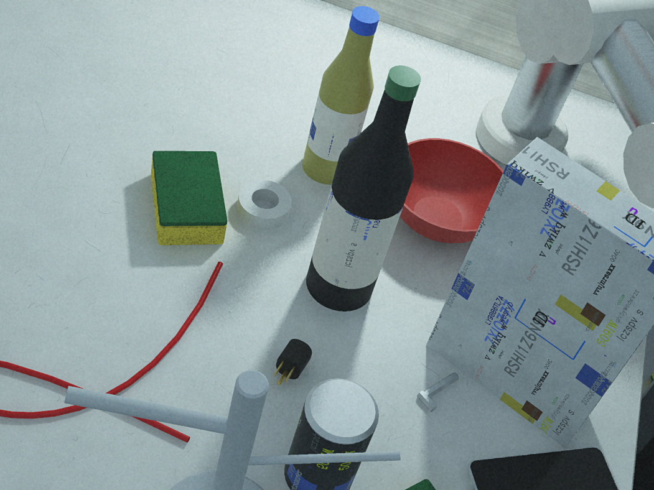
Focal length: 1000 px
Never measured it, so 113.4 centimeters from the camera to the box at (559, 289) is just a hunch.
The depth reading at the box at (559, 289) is 91.9 centimeters.
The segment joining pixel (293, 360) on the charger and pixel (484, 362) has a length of 20.2 centimeters.
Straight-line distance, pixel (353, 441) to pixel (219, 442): 16.9 centimeters.
